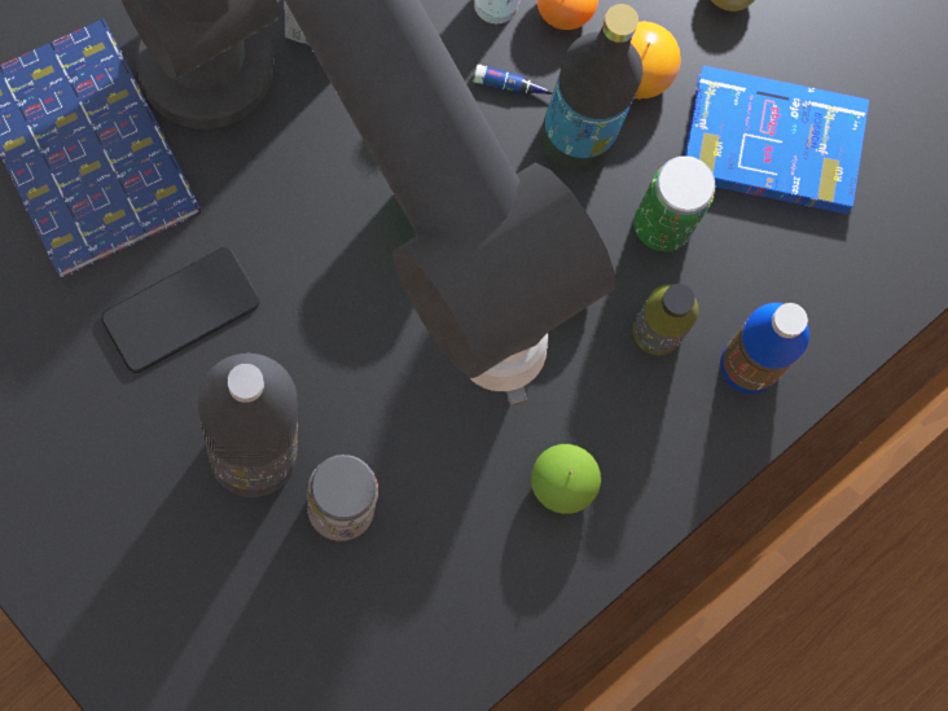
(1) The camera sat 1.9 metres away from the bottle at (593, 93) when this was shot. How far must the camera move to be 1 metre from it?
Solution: 0.9 metres
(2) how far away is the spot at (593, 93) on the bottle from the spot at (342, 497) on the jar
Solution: 0.4 metres
